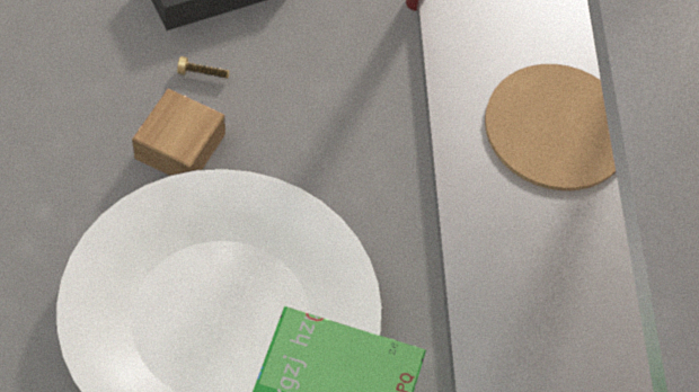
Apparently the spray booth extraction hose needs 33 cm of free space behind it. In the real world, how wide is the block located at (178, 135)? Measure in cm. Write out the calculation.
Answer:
Depth ≈ 73.1 cm
Opposite edges: (146, 120), (212, 152)
Apparent size = √((212 − 146)² + (152 − 120)²) = 73 px
Focal length ≈ 1210 px
Actual size = depth × apparent size / focal length = 73.1 × 73 / 1210 = 4.4 cm
